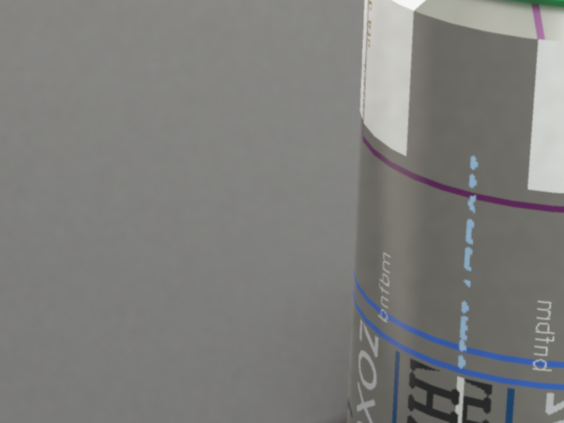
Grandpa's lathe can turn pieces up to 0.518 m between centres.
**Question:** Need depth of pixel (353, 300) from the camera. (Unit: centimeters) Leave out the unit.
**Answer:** 49.2

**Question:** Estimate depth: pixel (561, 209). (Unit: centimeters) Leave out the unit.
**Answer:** 43.9

